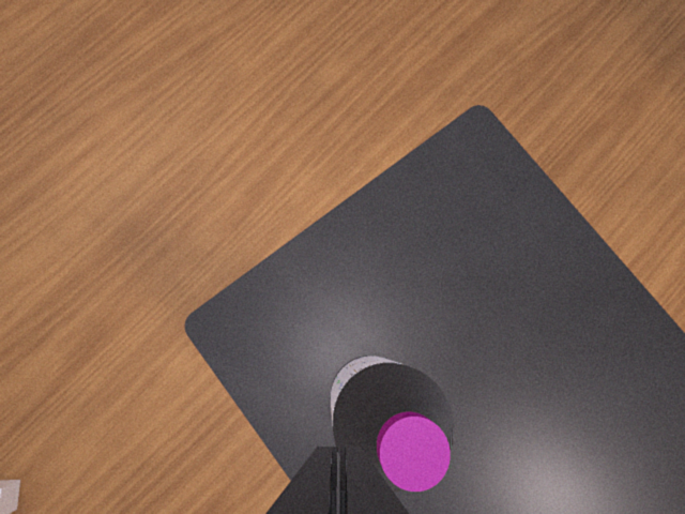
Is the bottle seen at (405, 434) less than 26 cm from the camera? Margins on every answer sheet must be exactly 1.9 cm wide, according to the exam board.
yes
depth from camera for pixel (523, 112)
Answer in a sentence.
The distance from the camera to pixel (523, 112) is 44.1 cm.
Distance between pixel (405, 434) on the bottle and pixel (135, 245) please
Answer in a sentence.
The 3D distance between pixel (405, 434) on the bottle and pixel (135, 245) comes to 30.9 cm.
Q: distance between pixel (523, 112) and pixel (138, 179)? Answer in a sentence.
Measured point to point, pixel (523, 112) and pixel (138, 179) are 36.8 cm apart.
